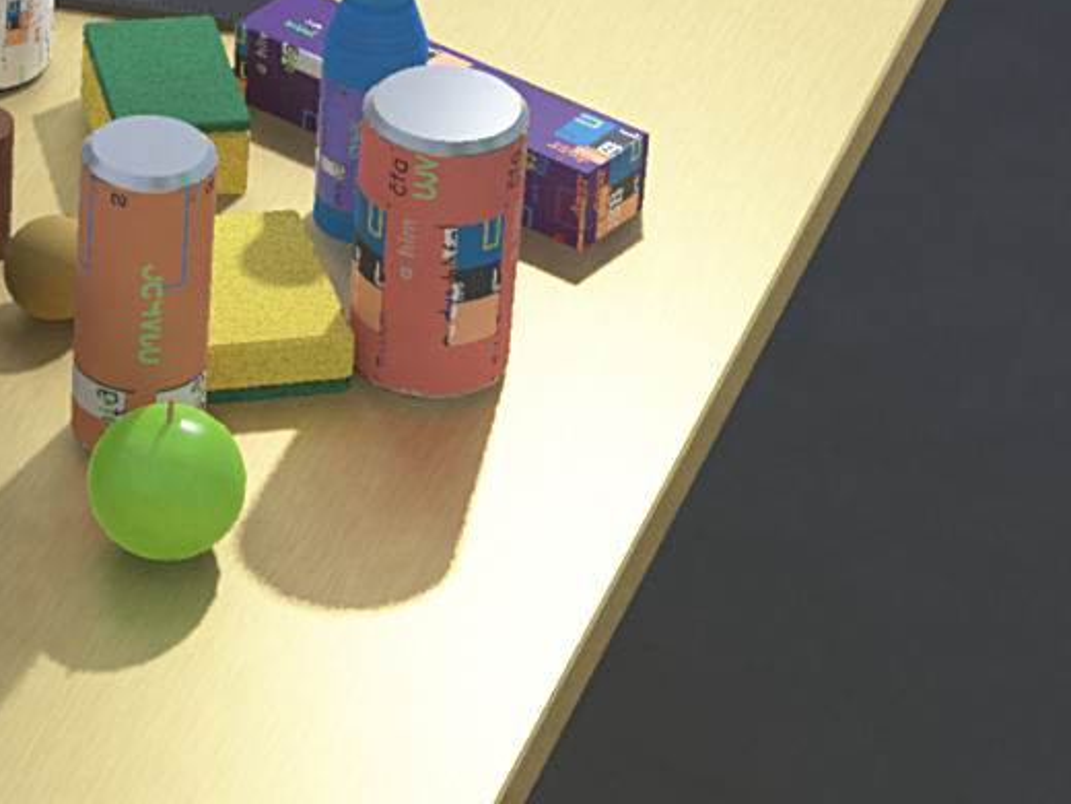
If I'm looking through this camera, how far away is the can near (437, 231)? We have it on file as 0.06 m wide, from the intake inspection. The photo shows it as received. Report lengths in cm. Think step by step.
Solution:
Actual span ≈ 6.0 cm (your figure)
Edges: (354, 227), (517, 238)
Span in pixels = √((517 − 354)² + (238 − 227)²) = 163 px
Focal length ≈ 6200 px
Depth = focal length × actual span ÷ span in pixels = 6200 × 6.0 ÷ 163 = 228.2 cm
